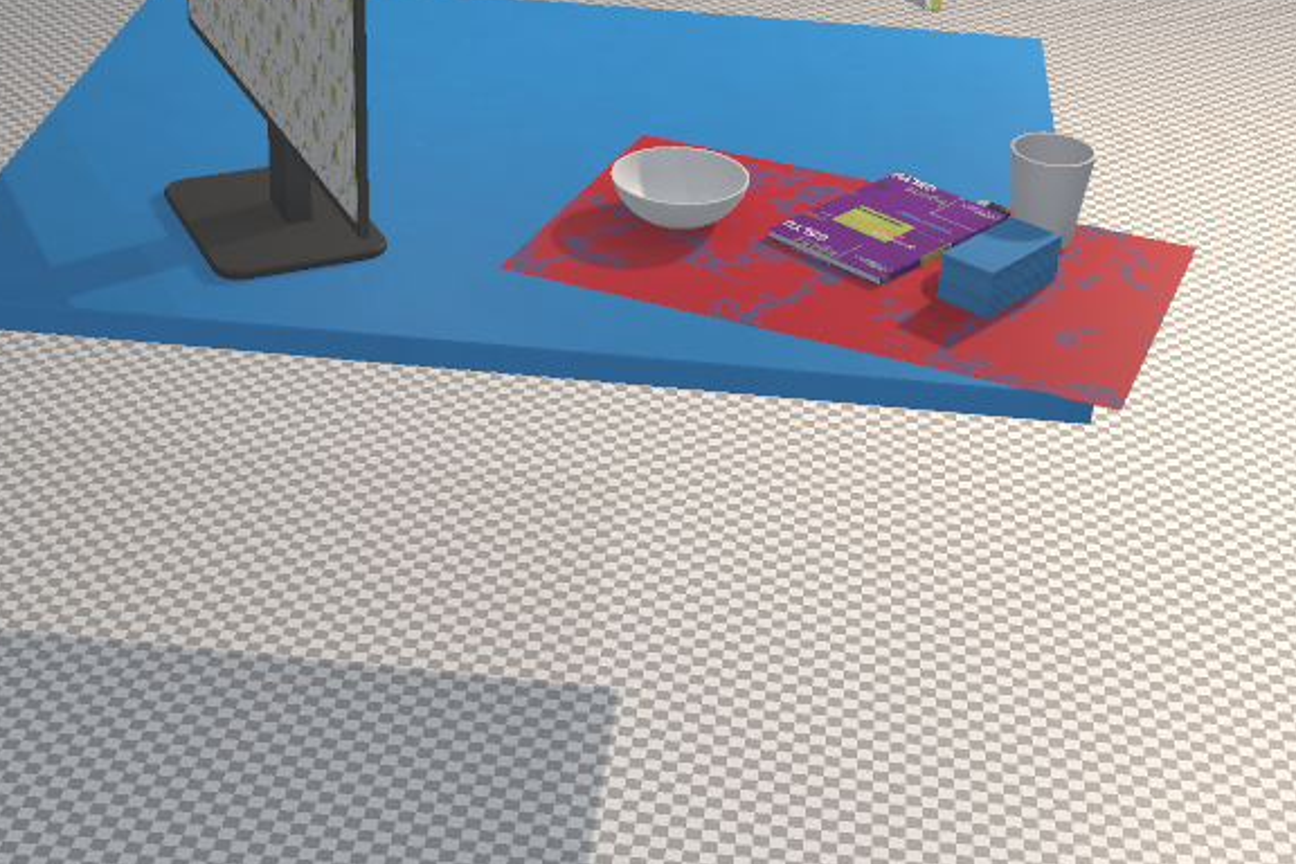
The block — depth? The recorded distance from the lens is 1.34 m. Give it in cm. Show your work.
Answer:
Depth = 134.0 cm (as stated)
There's nothing to calculate: the depth is 134.0 cm.
